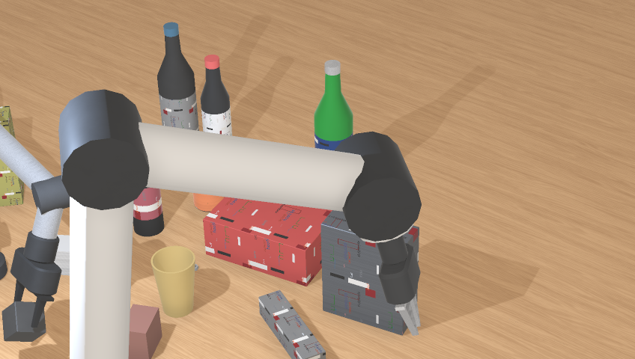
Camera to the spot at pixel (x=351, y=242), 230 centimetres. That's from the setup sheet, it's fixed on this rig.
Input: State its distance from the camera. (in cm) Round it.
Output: 230
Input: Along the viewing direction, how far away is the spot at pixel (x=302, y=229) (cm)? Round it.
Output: 248
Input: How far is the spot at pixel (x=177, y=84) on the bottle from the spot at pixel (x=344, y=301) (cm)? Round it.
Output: 63
